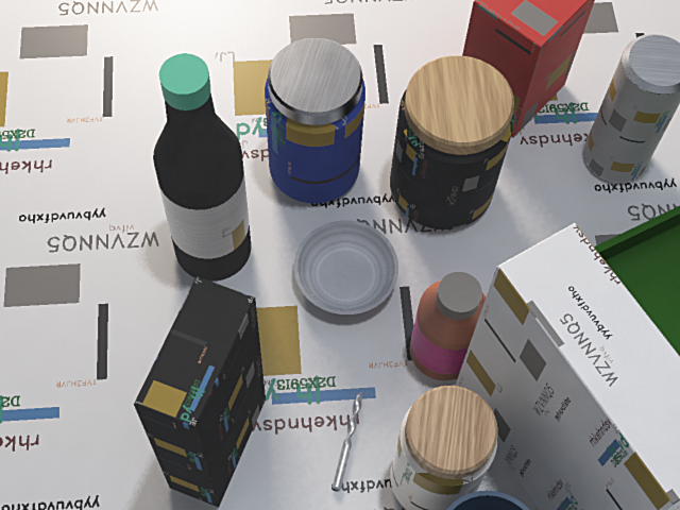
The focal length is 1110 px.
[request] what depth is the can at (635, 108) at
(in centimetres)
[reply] 81.7
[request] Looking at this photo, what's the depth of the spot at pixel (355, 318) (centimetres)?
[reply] 85.2
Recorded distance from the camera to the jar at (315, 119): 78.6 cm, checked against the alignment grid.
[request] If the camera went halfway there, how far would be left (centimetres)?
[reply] 39.3
